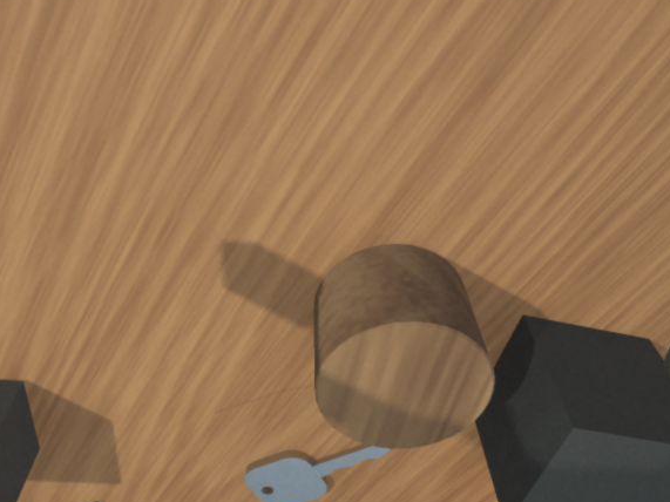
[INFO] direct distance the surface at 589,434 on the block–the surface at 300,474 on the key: 3.6 inches
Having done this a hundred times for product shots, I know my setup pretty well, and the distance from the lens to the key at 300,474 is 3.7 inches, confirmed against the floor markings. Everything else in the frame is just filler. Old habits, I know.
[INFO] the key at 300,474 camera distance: 3.7 inches
